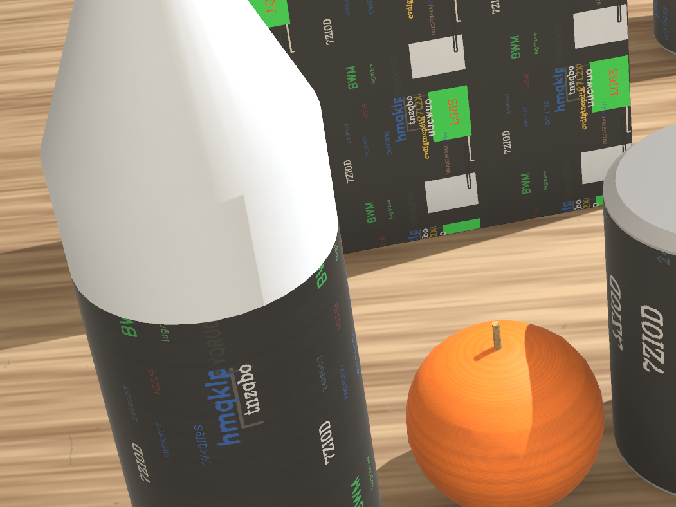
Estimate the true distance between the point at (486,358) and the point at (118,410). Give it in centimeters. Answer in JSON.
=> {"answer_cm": 13.4}
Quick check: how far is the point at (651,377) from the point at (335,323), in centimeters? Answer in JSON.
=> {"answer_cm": 13}
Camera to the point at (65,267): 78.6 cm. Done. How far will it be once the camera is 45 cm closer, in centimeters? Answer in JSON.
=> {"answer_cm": 33.6}
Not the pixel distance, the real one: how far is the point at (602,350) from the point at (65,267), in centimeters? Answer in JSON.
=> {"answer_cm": 23.8}
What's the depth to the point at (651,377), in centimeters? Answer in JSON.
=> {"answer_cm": 60.2}
